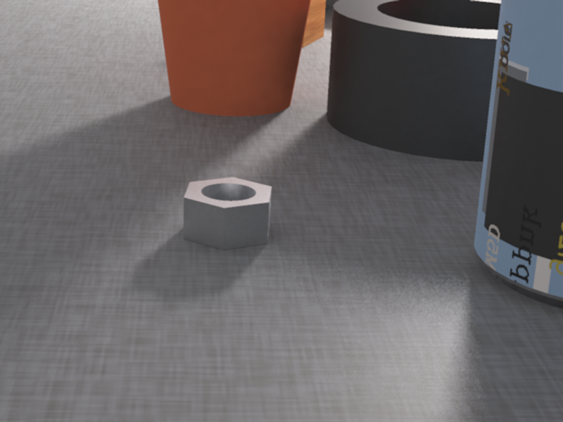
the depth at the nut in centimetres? I'd estimate 32.6 cm.
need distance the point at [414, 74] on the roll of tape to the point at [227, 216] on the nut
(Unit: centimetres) Just about 13 cm.
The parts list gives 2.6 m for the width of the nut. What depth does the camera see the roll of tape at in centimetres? The depth is 42.4 cm.
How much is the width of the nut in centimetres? About 2.6 cm, going by the photo. Is 2.6 m a typo?
